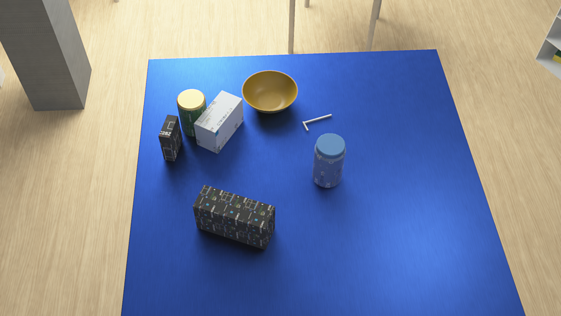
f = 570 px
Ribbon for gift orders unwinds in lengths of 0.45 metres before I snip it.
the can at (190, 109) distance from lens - 1.43 metres
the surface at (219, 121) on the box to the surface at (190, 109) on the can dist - 0.08 metres
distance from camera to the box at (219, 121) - 1.44 metres
